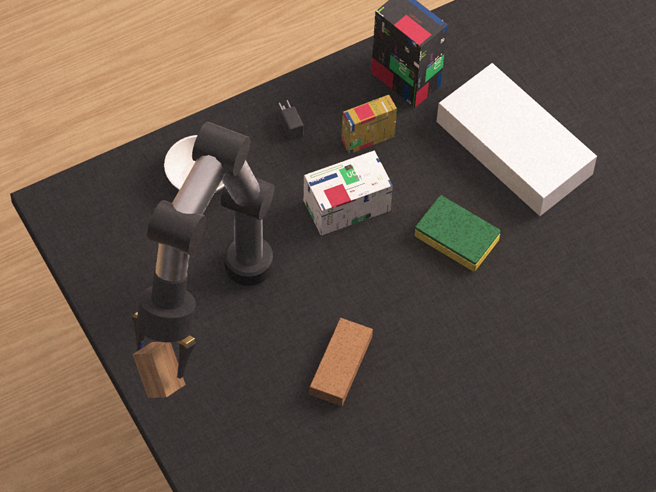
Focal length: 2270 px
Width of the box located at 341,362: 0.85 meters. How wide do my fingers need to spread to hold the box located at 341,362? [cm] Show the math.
0.85 meters can't be right, so I'll go by the picture.
Depth ≈ 319.8 cm
Edges: (324, 354), (357, 369)
Apparent span = √((357 - 324)² + (369 - 354)²) = 36 px
Real span = depth × apparent span / focal length = 319.8 × 36 / 2270 = 5.1 cm
